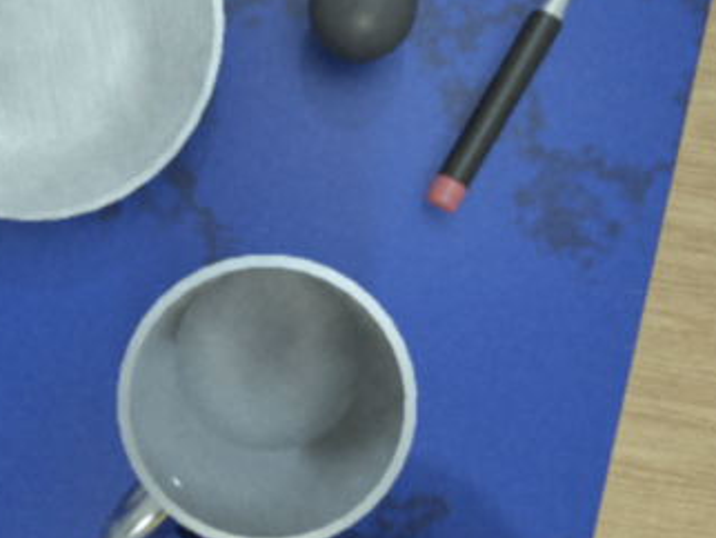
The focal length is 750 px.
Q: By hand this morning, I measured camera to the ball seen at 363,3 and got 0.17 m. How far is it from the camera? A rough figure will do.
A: 0.17 m.
